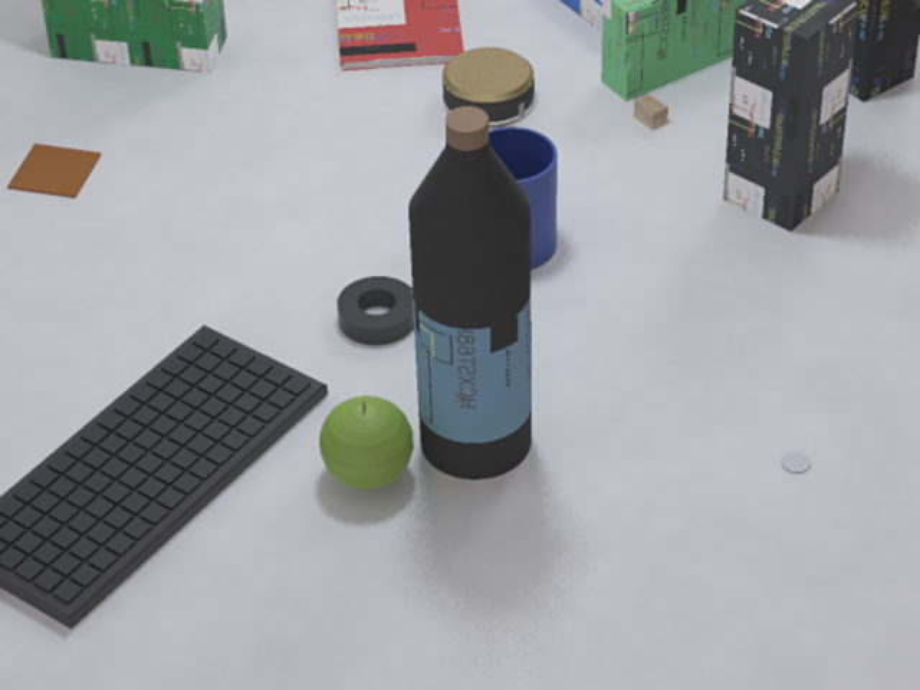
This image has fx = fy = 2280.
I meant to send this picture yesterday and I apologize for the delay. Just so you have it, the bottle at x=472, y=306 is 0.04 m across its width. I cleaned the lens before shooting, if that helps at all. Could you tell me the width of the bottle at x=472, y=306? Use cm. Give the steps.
True span = 4.0 cm (as stated)
There's nothing to calculate: the width is 4.0 cm.
